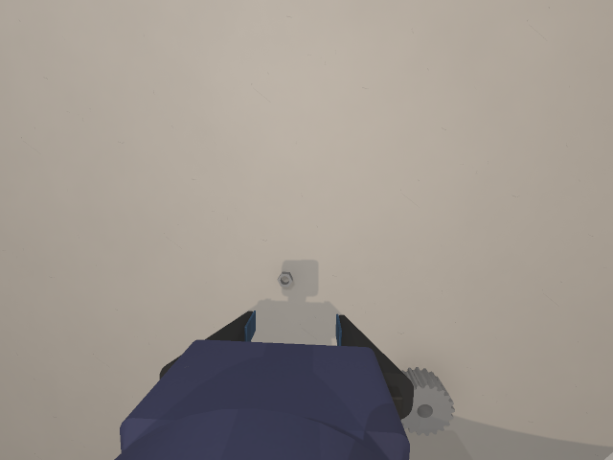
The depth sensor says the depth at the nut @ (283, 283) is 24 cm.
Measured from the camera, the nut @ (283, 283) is 24 cm away.
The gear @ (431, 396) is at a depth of 23 cm.
